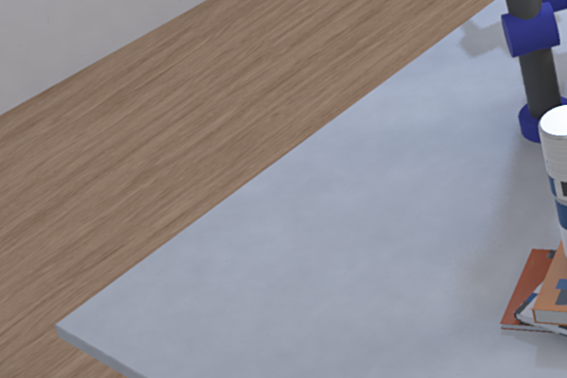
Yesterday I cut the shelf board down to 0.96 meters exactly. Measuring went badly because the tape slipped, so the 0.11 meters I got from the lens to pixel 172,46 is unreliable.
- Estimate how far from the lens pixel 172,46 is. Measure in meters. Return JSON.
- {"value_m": 5.3}
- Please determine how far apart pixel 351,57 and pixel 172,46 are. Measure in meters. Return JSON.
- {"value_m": 0.56}
